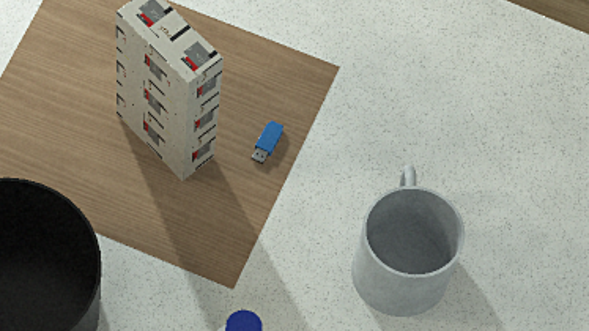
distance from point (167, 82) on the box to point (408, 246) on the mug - 0.3 m
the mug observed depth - 1.7 m
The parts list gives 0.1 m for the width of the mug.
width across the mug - 0.1 m
